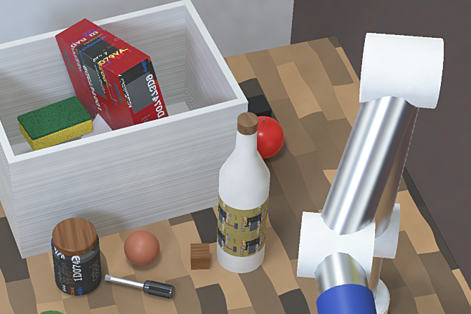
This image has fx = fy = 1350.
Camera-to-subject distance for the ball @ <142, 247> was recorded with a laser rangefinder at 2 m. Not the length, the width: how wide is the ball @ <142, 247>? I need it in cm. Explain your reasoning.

Depth = 200.0 cm, as given
Edge pixels: (124, 247), (158, 247)
Apparent size = 158 - 124 = 34 px
Physical size = depth * apparent size / focal length = 200.0 * 34 / 1350 = 5.0 cm
